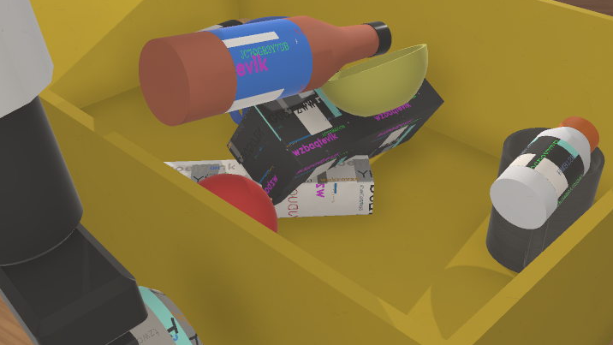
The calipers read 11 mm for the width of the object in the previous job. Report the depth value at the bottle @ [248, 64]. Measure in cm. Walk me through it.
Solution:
Actual span ≈ 5.7 cm
Opposite edges: (259, 23), (272, 100)
Span in pixels = sqrt((272 - 259)^2 + (100 - 23)^2) = 78 px
Focal length ≈ 700 px
Distance = focal length * actual span / span in pixels = 700 * 5.7 / 78 = 51.2 cm
